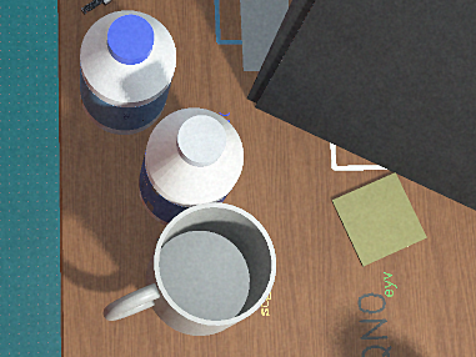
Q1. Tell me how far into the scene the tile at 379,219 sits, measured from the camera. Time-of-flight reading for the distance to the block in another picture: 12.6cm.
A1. 87.9cm

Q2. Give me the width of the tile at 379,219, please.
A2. 5.3cm

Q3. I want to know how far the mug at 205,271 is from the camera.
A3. 85.6cm

